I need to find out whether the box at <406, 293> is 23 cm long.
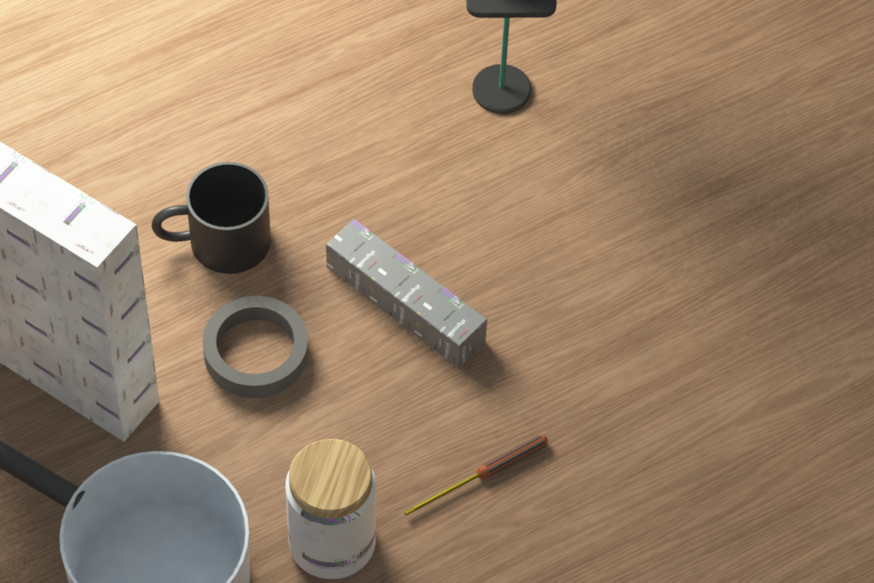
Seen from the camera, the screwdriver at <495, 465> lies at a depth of 257 cm.
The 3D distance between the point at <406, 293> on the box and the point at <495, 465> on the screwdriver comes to 20 cm.
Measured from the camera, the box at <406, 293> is 263 cm away.
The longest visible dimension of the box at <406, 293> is 18 cm.
